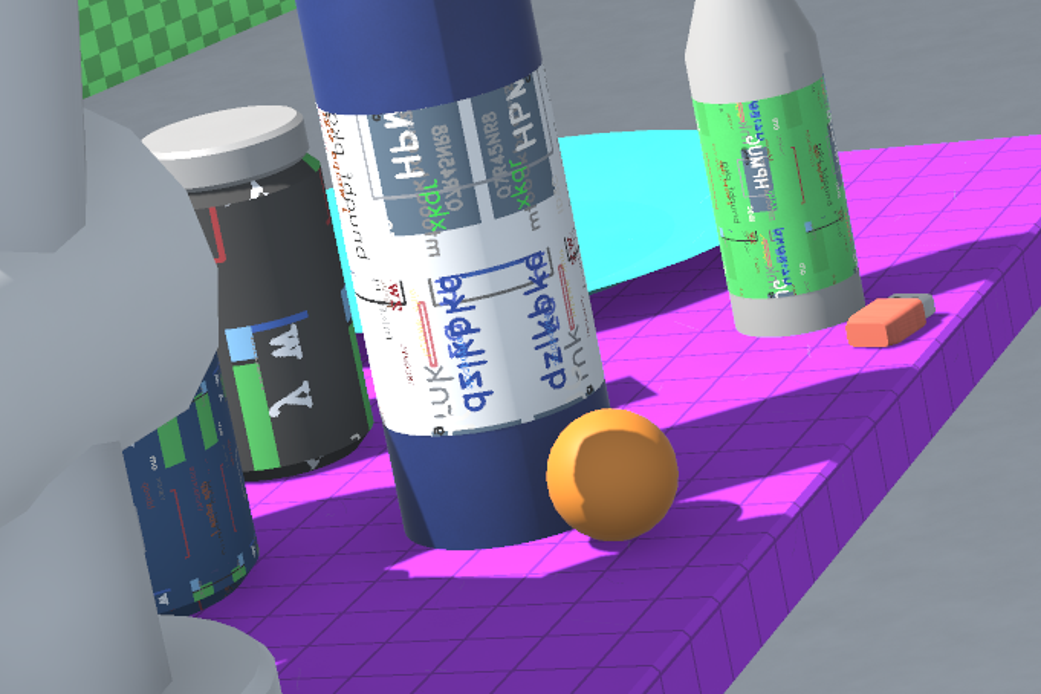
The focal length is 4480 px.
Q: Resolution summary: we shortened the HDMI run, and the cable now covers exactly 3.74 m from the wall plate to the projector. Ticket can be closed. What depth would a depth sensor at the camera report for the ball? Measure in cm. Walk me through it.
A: Actual size ≈ 4.2 cm
Endpoints: (548, 474), (677, 474)
Size in the image = 677 - 548 = 129 px
Depth = focal length · actual size / size in the image = 4480 · 4.2 / 129 = 145.9 cm
